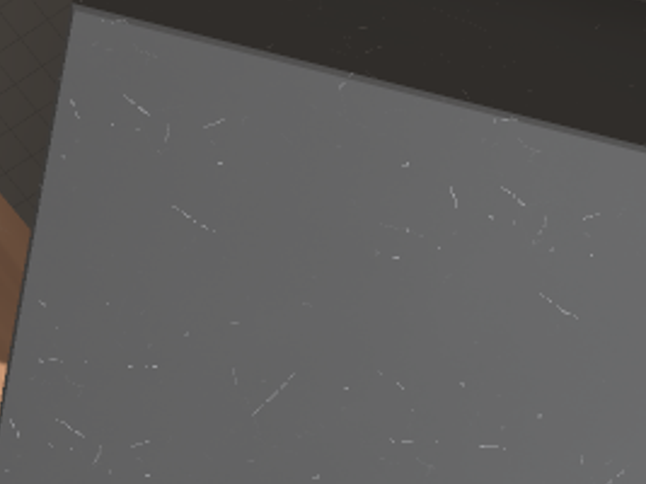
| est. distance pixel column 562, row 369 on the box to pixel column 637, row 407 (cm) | 1.6 |
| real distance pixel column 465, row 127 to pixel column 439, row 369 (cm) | 4.5 |
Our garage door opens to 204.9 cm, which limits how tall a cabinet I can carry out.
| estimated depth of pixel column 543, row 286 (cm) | 24.3 |
